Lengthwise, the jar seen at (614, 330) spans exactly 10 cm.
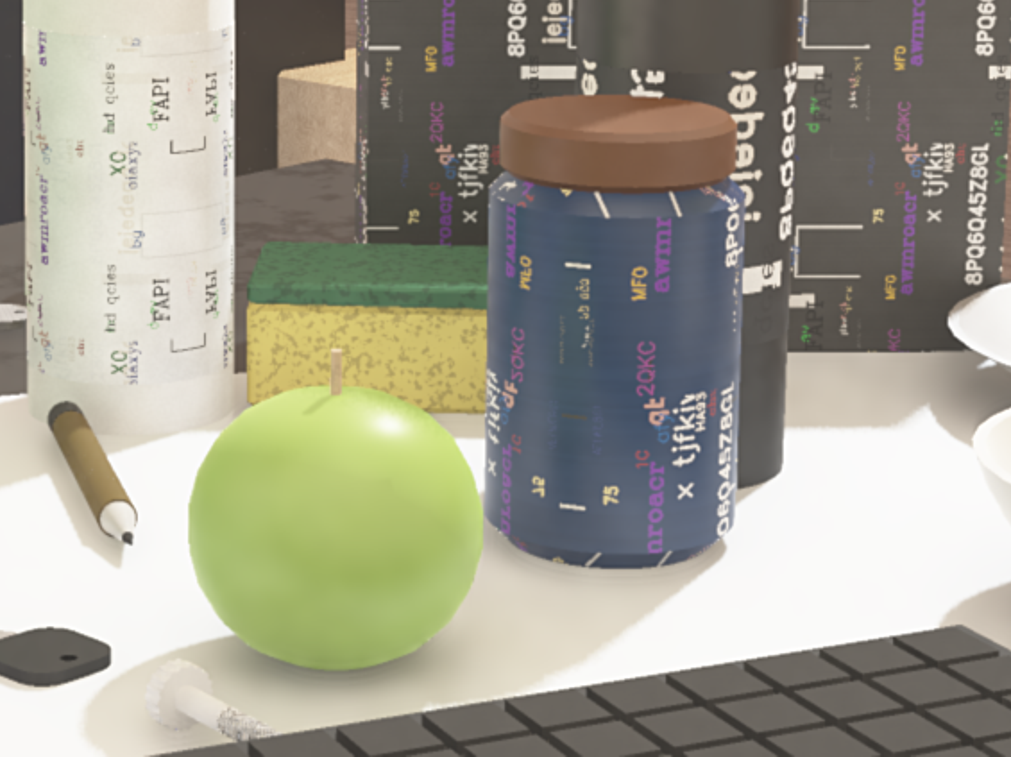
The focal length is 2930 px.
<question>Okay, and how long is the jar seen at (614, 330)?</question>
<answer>10 cm</answer>
